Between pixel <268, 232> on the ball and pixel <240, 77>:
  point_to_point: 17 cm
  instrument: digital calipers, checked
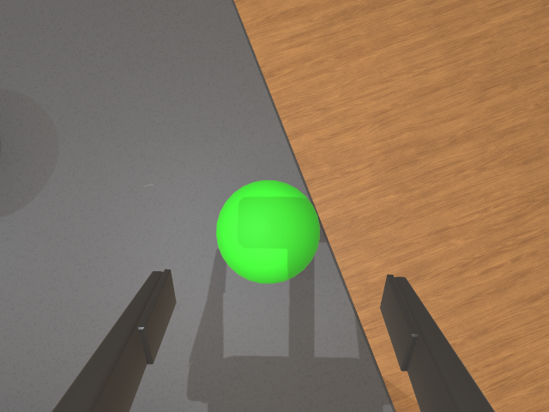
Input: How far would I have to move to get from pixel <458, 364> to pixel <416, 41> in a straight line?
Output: 170.2 cm
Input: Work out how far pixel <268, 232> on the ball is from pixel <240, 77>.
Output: 17 cm
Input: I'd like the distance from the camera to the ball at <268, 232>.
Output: 21.7 cm
